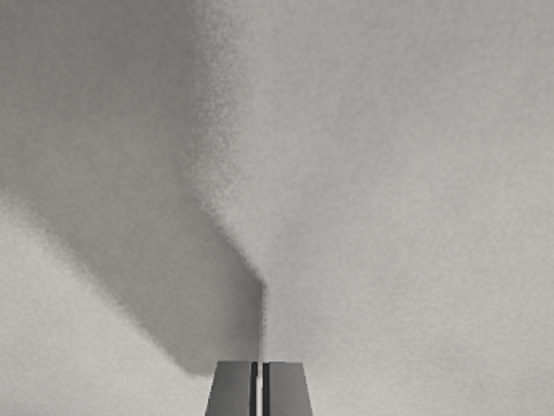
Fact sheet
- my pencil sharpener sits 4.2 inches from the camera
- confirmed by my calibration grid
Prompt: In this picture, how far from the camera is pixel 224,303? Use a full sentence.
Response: Along the camera's viewing axis, pixel 224,303 is 3.2 inches out.

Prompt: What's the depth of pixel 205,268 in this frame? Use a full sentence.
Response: The depth at pixel 205,268 is 3.1 inches.

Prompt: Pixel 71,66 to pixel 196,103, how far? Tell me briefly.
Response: Straight-line distance, pixel 71,66 to pixel 196,103: 0.6 inches.

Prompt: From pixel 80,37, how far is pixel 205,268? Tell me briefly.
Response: Straight-line distance, pixel 80,37 to pixel 205,268: 1.4 inches.

